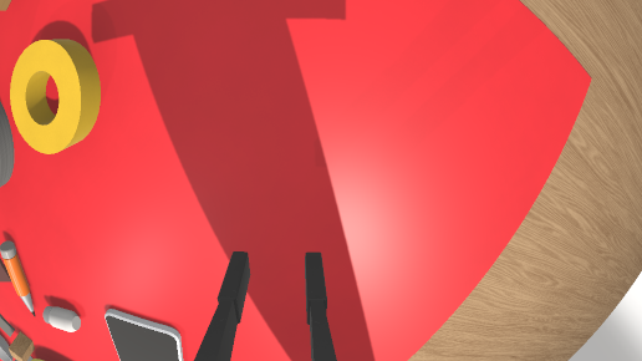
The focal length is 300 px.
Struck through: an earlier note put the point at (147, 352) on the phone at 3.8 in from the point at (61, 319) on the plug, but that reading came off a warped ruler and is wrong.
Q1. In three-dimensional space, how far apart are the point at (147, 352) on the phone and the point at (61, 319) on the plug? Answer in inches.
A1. They're about 3.6 in apart.

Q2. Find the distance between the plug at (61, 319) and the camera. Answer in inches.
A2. 7 in from the camera.

